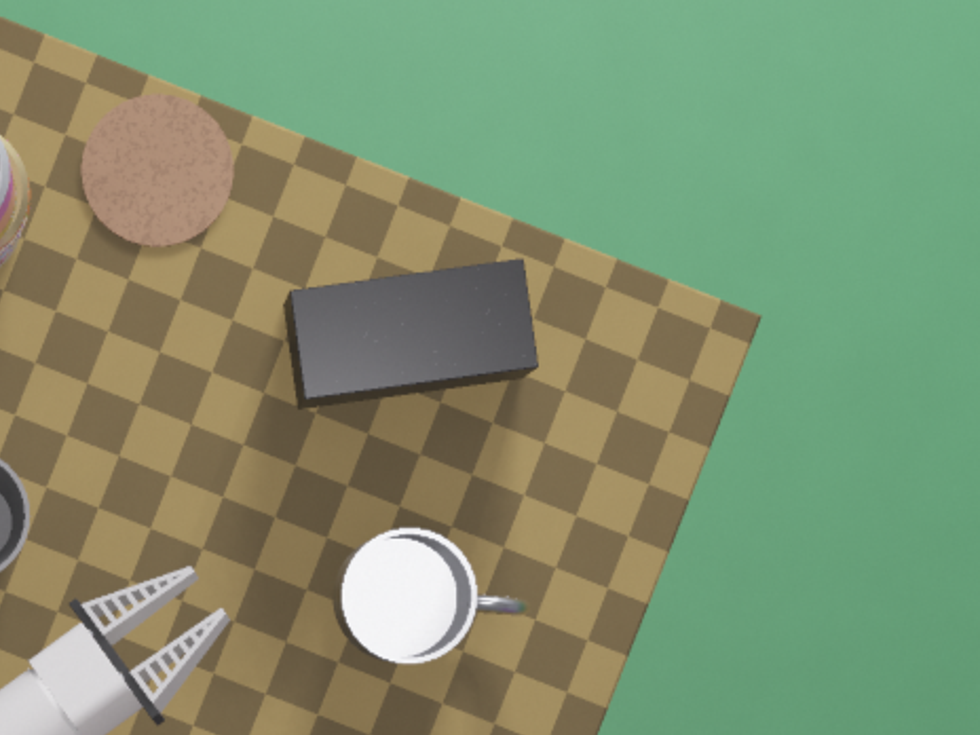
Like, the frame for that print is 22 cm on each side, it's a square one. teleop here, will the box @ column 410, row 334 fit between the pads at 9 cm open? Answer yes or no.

Yes.

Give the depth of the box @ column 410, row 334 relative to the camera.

The depth is 186 cm.

